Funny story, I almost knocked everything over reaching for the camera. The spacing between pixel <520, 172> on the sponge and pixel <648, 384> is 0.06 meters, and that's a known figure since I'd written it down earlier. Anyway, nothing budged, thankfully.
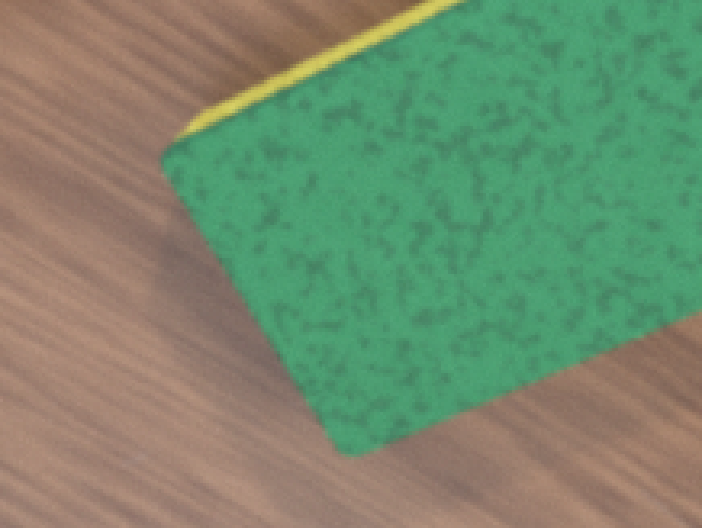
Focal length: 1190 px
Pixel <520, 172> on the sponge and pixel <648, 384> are 0.06 meters apart.
